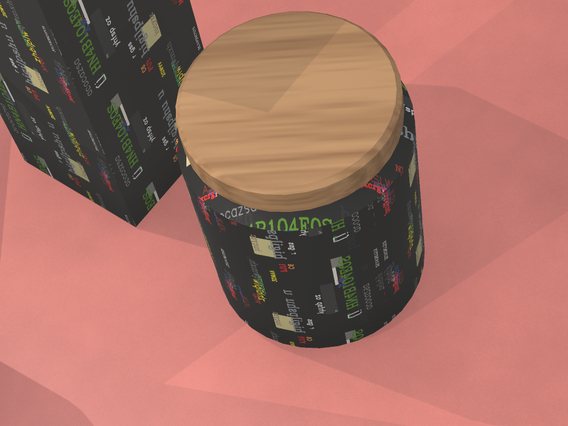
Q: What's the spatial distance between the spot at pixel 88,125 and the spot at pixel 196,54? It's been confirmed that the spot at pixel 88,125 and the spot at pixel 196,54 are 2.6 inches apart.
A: 2.6 inches.
